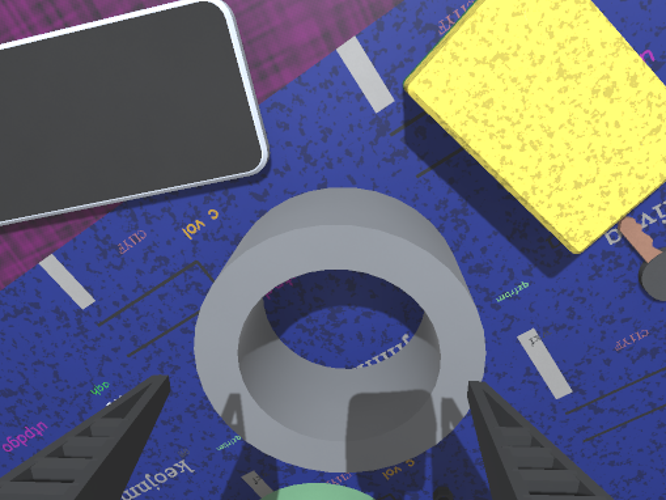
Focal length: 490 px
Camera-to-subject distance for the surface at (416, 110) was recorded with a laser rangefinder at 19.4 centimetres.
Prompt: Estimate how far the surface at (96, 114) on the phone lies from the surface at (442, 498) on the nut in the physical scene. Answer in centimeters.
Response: 25.6 centimetres.

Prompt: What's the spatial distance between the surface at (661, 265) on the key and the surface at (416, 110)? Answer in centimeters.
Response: 12.7 centimetres.

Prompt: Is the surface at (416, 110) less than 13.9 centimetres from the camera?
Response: No.

